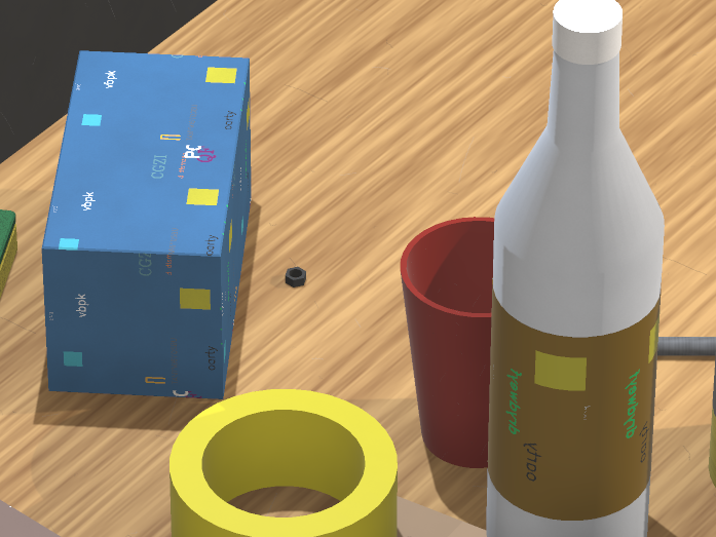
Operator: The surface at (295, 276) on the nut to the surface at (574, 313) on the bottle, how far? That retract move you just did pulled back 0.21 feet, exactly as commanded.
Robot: Estimated: 1 foot.
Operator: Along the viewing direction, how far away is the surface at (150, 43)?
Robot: 11.9 feet, roughly.
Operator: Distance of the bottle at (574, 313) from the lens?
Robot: Estimated at 7 feet.
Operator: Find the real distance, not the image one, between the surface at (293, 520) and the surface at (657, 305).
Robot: My estimate is 0.6 feet.
